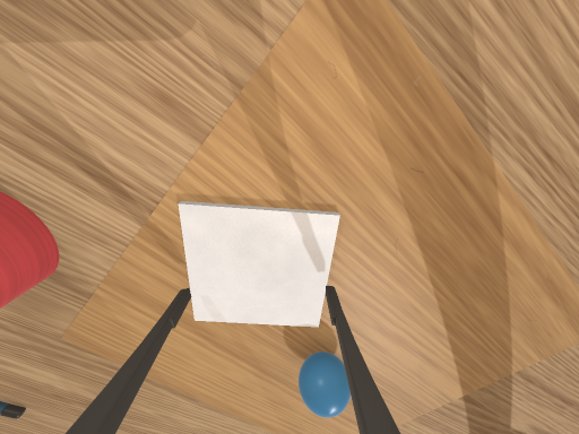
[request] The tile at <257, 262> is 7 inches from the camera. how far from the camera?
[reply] 7 inches.
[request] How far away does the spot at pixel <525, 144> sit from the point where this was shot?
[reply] Approx. 5.8 inches.
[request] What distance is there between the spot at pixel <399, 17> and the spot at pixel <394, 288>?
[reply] Approx. 7.7 inches.
